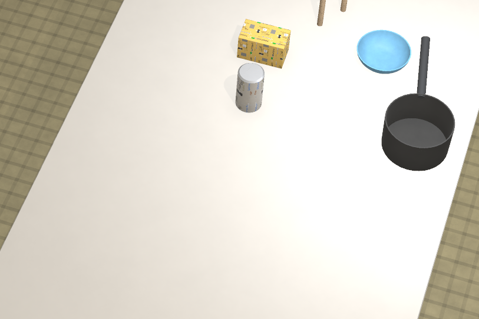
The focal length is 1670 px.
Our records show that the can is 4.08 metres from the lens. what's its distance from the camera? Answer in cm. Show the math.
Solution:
Depth ≈ 408.0 cm (your figure)
No estimate is needed, so the answer is 408.0 cm.
